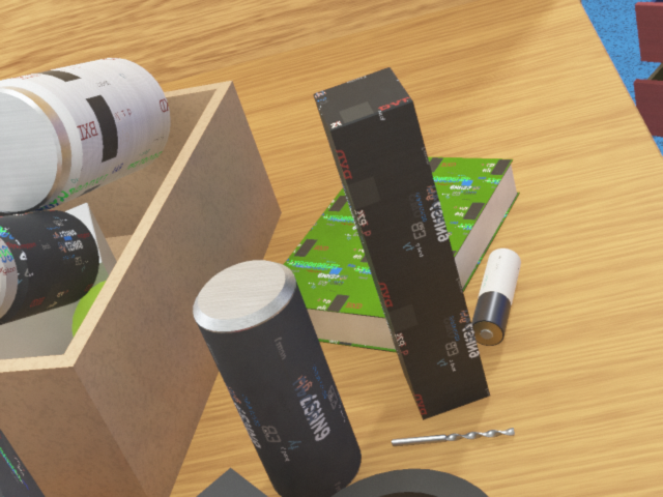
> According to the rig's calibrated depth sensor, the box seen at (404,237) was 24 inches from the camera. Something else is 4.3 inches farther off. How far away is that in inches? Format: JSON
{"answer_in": 28.3}
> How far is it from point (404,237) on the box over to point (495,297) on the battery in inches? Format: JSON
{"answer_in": 6.1}
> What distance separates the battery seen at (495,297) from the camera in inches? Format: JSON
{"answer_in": 29.1}
